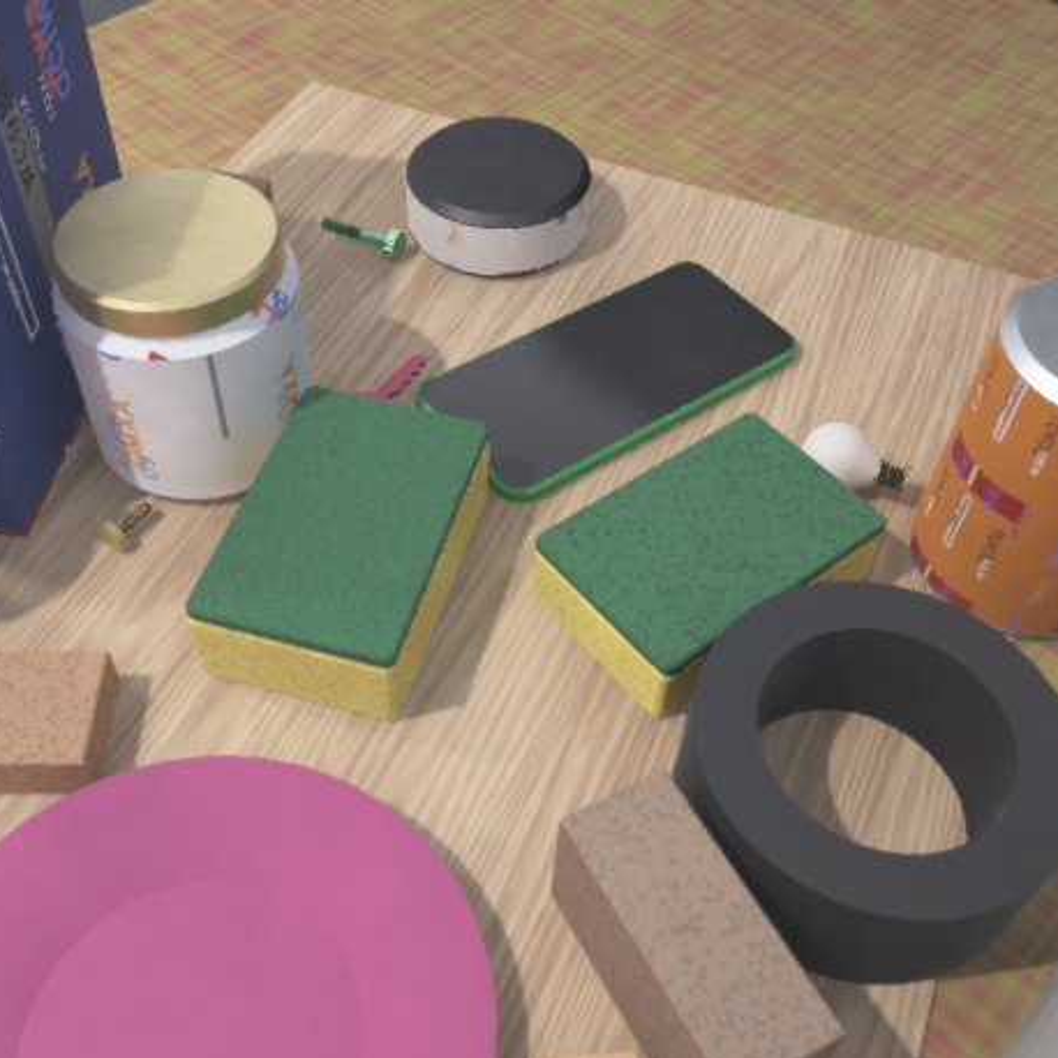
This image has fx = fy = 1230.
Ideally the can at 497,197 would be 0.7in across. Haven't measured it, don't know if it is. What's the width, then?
3.2in
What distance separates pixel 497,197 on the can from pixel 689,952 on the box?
13.8in
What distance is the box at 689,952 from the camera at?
12.5in
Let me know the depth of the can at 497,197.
21.5in
